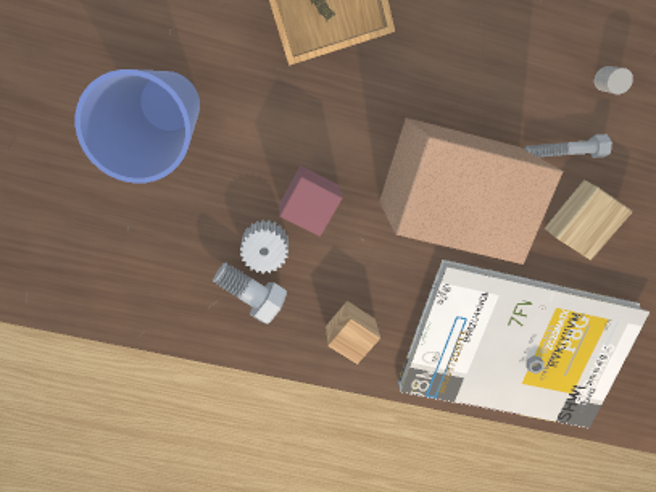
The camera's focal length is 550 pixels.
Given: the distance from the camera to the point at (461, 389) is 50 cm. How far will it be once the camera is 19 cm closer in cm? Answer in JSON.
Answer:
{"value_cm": 31}
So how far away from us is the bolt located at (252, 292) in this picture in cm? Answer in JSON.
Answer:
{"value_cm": 44}
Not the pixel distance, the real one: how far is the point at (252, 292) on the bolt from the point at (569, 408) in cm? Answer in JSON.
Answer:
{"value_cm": 31}
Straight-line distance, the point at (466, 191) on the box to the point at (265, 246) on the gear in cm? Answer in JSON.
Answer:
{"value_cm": 16}
